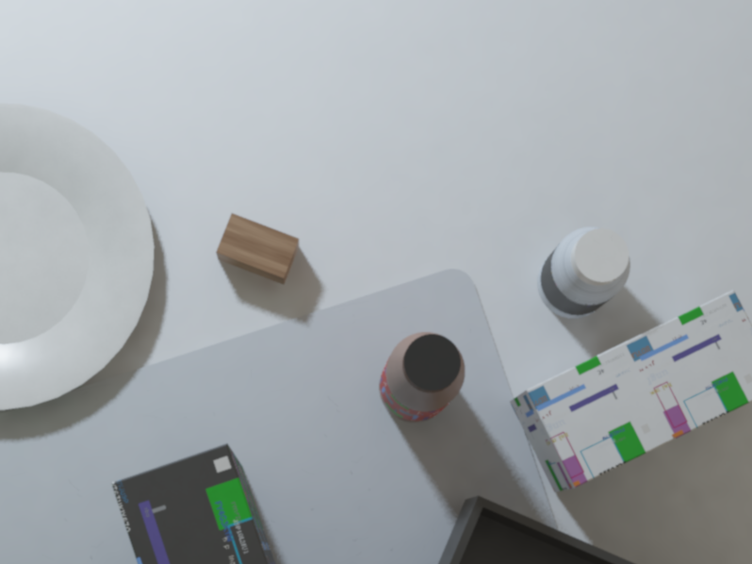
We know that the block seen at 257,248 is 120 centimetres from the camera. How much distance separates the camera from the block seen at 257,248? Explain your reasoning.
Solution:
Depth = 120.0 cm (given)
There's nothing to calculate: the depth is 120.0 cm.
